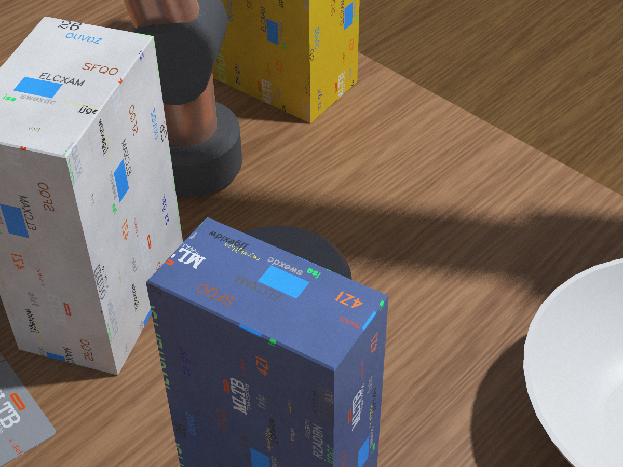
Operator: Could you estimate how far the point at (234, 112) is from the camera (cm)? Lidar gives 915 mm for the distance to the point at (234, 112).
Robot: 91.5 centimeters.
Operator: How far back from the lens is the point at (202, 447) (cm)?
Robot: 56.1 centimeters.
